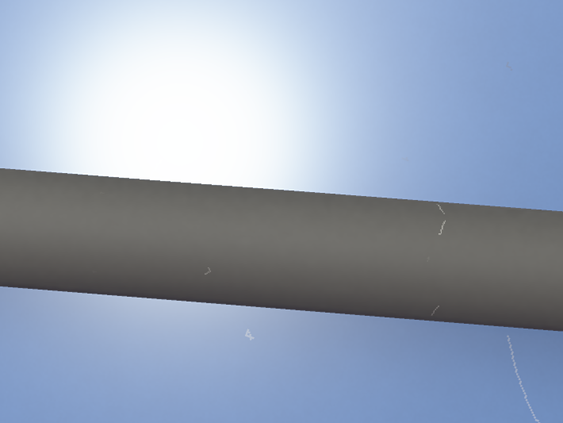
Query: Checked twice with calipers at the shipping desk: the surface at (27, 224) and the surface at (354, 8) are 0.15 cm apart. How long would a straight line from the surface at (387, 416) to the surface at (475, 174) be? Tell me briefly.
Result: ~5.7 cm
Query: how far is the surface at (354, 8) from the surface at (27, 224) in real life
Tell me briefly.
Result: About 8.9 cm, going by the photo. Is 0.15 cm a typo?
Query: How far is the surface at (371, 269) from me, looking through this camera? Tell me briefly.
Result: I'd say 21.1 cm.
